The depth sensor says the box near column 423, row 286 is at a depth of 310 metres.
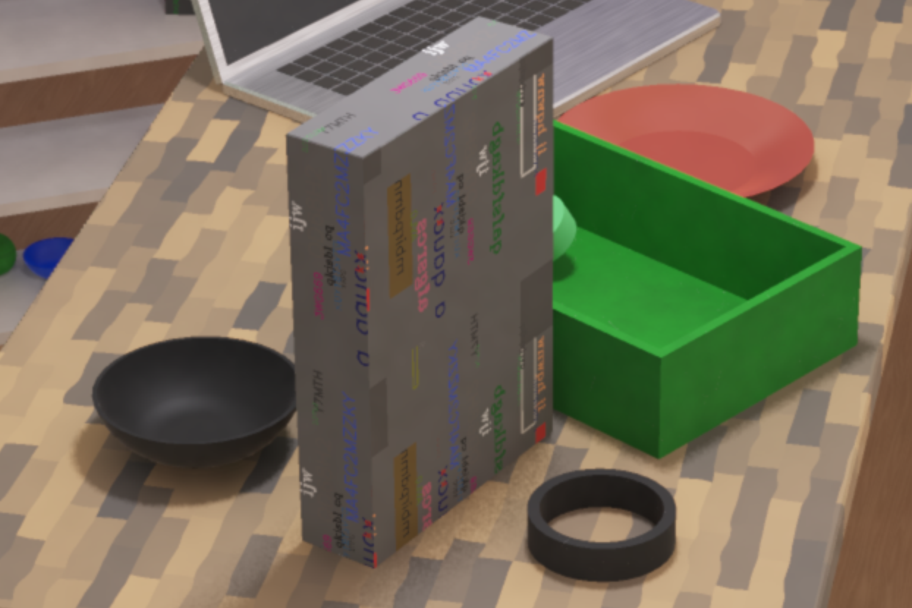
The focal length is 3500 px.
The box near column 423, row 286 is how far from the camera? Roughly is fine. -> 310 metres can't be right. It looks like about 2.1 metres.
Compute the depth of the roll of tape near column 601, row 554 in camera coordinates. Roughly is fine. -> 2.1 metres
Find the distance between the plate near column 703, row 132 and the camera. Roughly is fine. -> 2.6 metres
